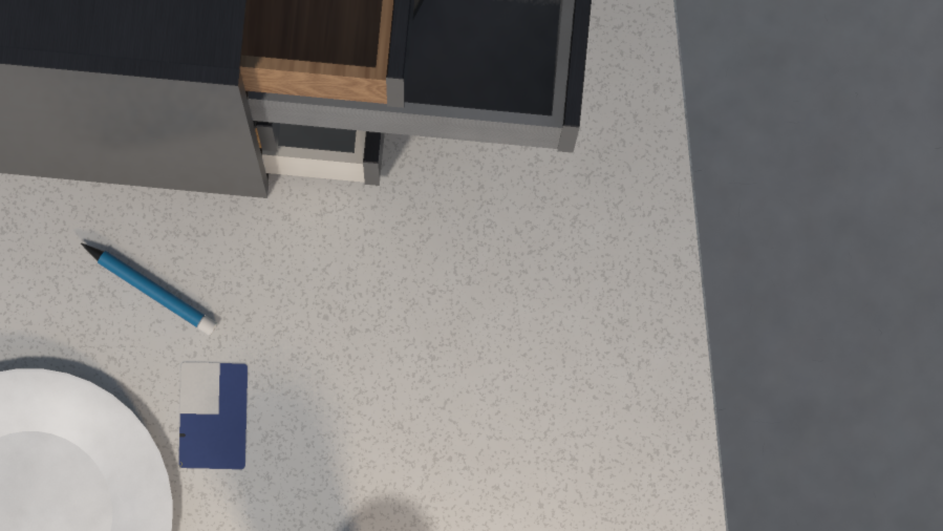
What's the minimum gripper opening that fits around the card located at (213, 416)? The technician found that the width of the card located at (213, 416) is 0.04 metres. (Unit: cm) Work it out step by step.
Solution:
Real span ≈ 4.0 cm (given)
No estimate is needed, so the answer is 4.0 cm.
